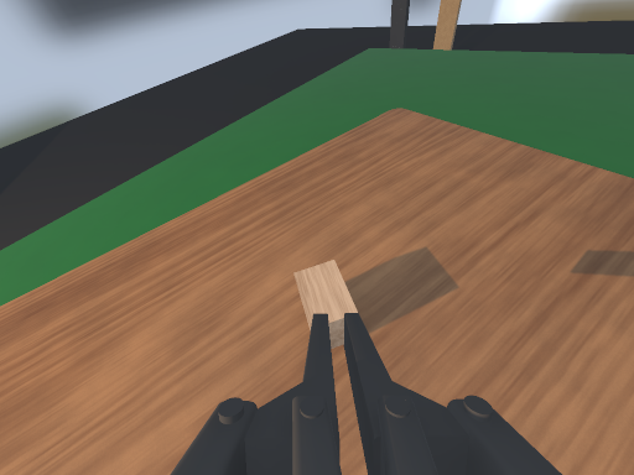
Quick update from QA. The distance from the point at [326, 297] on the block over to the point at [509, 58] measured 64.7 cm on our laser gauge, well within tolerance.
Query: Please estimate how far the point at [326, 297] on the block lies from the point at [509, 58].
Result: 64.7 cm
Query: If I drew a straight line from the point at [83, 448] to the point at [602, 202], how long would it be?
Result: 45.8 cm
